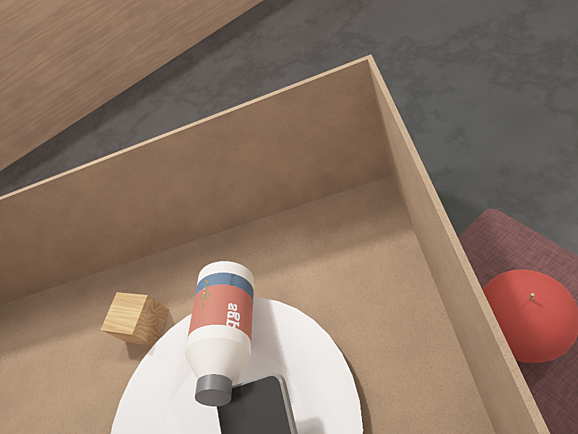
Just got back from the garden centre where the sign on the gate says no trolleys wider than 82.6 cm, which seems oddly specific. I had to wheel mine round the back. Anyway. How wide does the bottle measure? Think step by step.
Depth ~ 37.8 cm
Edges: (189, 328), (251, 339)
Apparent size = sqrt((251 - 189)**2 + (339 - 328)**2) = 63 px
Focal length ~ 420 px
Real size = depth * apparent size / focal length = 37.8 * 63 / 420 = 5.7 cm
